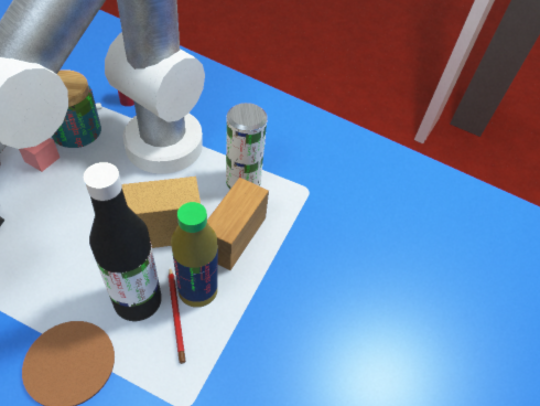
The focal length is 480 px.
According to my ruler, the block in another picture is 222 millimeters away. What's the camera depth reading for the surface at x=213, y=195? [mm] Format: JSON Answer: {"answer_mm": 711}
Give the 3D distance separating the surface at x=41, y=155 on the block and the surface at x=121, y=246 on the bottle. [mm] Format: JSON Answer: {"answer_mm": 323}
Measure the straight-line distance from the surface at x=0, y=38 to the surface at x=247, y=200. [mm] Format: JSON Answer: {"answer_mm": 327}
